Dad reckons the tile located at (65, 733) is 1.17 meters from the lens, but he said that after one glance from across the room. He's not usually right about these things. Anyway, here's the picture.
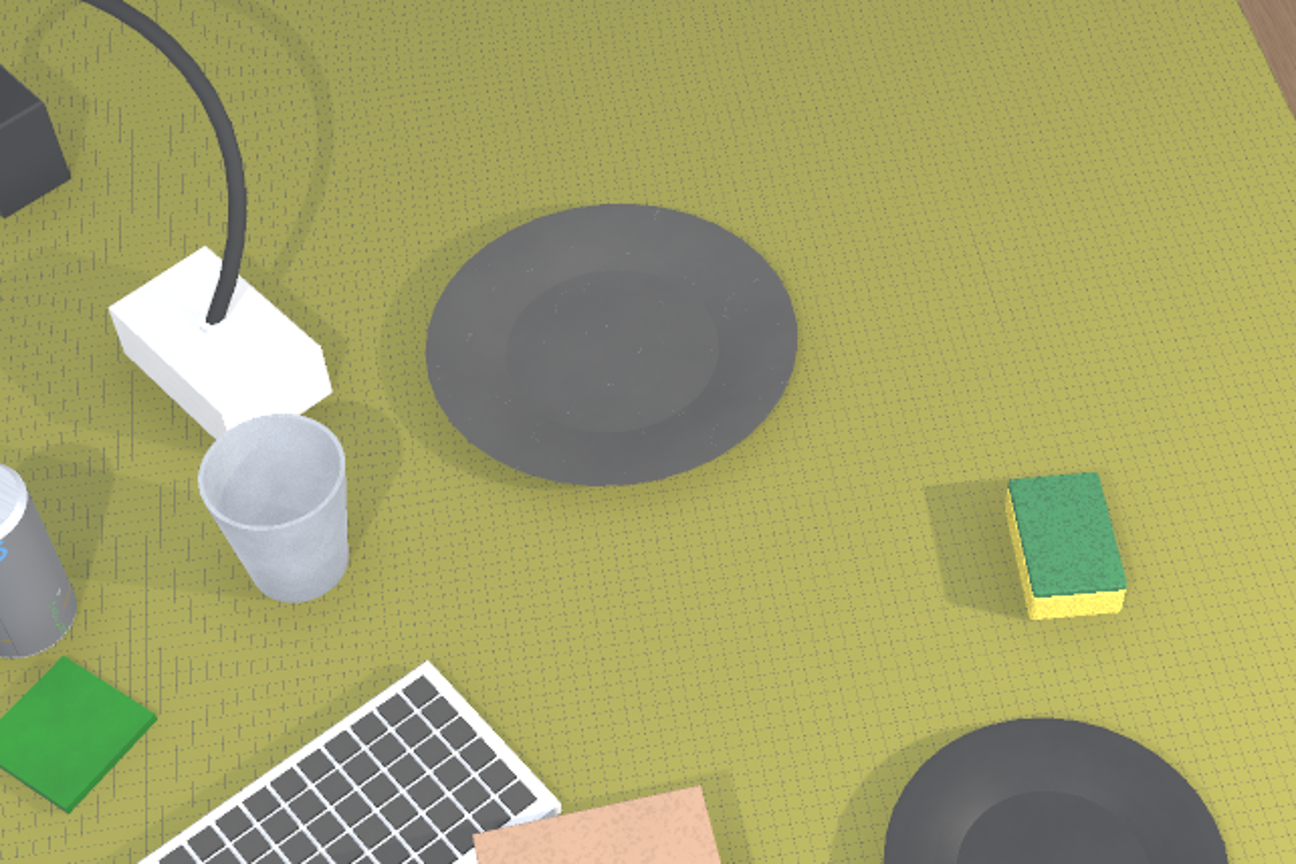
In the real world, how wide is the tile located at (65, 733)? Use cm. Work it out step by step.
Depth: about 127.7 cm
Edge pixels: (20, 781), (110, 685)
Span in the image = sqrt((110 - 20)^2 + (781 - 685)^2) = 132 px
Focal length: about 2130 px
True span = depth * span in the image / focal length = 127.7 * 132 / 2130 = 7.9 cm
